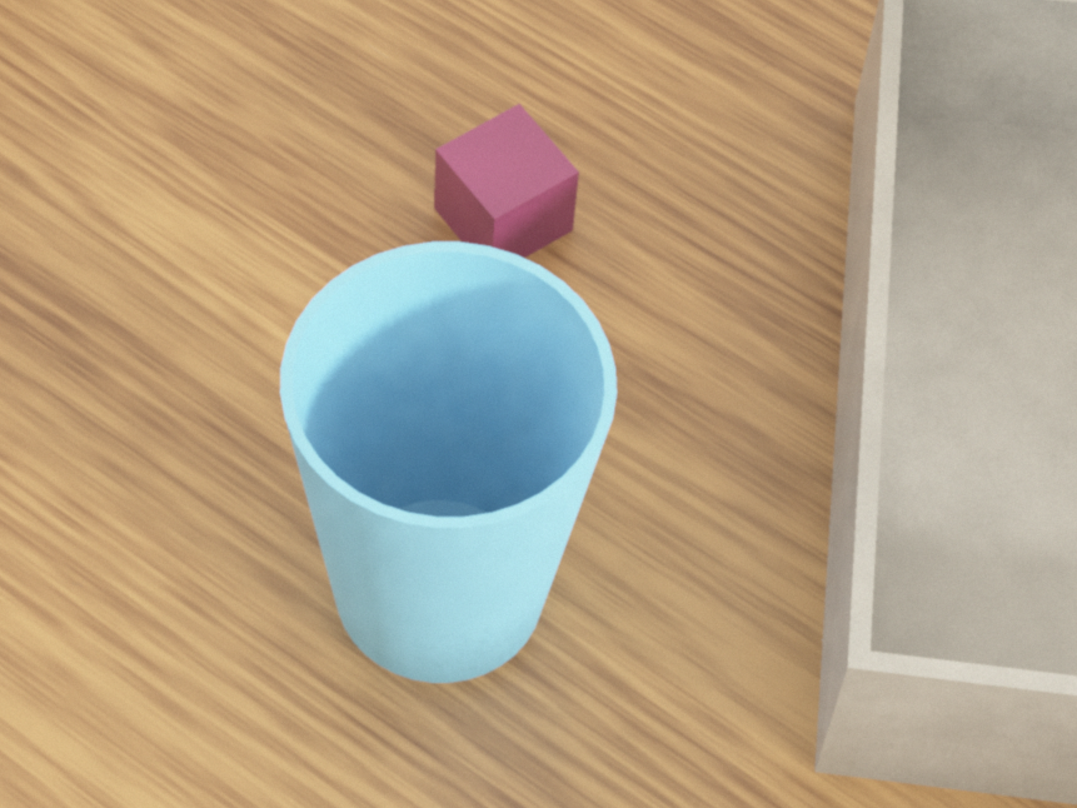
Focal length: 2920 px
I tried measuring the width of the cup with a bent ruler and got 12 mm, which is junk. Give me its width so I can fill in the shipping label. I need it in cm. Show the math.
Depth ≈ 73.0 cm
Opposite edges: (282, 400), (578, 509)
Span in the image = √((578 − 282)² + (509 − 400)²) = 315 px
Physical span = depth × span in the image ÷ focal length = 73.0 × 315 ÷ 2920 = 7.9 cm
